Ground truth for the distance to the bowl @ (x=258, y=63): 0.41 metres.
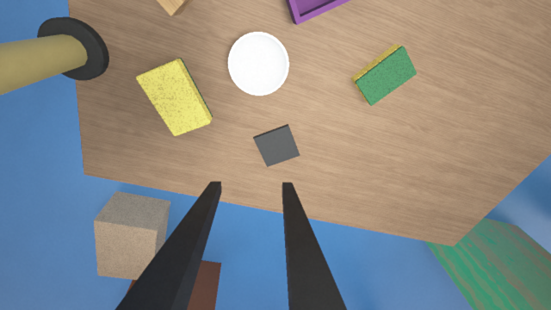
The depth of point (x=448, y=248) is 1.467 metres.
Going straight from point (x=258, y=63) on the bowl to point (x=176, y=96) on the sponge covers 0.15 metres.
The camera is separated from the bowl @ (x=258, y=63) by 0.41 metres.
